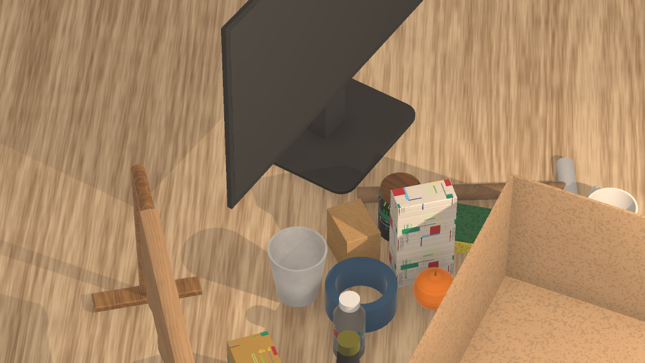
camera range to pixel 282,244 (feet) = 13
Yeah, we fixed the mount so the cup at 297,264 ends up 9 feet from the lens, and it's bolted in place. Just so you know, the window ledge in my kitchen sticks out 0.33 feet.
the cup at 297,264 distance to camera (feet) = 9
